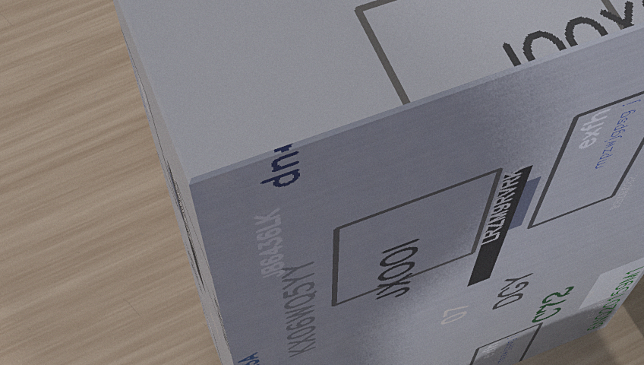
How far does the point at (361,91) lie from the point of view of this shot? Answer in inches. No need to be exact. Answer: Around 8 inches
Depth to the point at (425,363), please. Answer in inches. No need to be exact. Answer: Around 14 inches
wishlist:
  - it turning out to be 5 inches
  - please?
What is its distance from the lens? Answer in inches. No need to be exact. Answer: Around 14 inches
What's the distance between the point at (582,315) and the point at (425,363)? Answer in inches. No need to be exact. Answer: Around 3 inches
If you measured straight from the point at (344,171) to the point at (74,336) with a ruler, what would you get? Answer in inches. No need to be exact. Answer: Around 10 inches
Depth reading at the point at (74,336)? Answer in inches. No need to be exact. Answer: Around 17 inches
